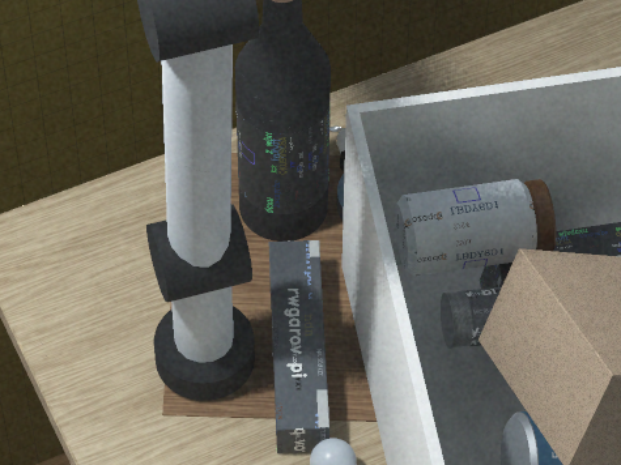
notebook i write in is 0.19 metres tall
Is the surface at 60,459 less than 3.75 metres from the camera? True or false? true
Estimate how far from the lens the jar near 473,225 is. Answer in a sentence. Along the camera's viewing axis, the jar near 473,225 is 1.93 metres out.
